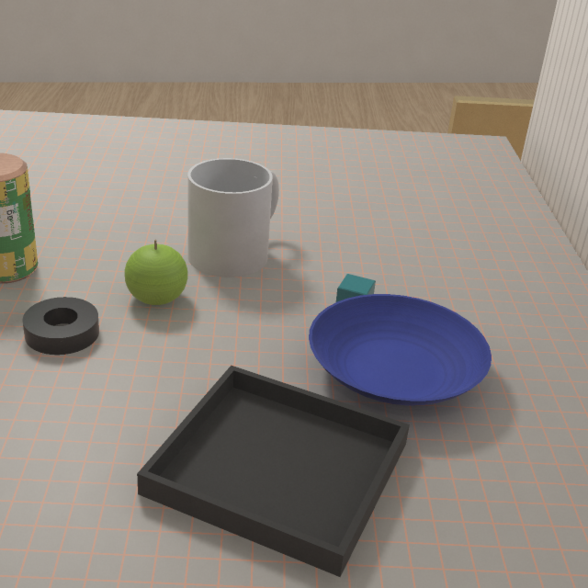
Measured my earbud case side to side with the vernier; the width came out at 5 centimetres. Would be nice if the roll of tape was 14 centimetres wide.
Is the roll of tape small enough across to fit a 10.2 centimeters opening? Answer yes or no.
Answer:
Yes.
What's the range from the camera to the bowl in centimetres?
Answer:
80.8 centimeters.
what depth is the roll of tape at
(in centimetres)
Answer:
77.3 centimeters.
